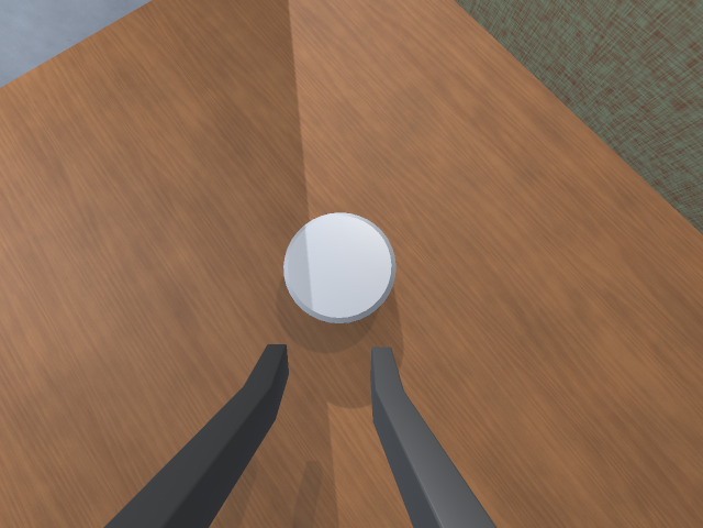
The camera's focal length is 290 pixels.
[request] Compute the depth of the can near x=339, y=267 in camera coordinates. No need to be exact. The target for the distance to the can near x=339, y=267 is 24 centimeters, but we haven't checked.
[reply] 21 centimeters
